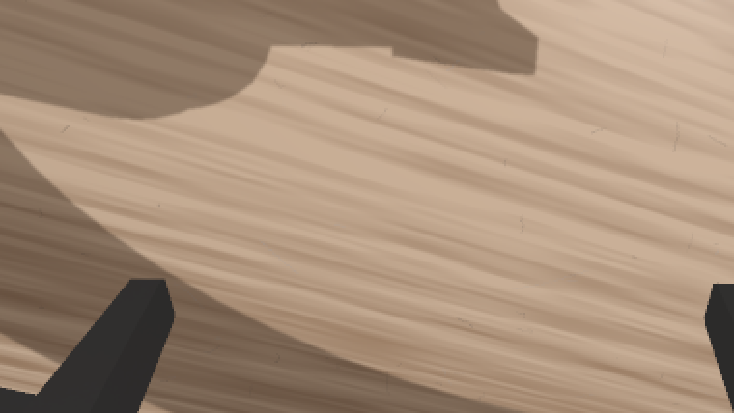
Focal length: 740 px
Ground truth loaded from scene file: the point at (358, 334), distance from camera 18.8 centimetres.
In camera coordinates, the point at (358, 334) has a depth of 18.8 centimetres.
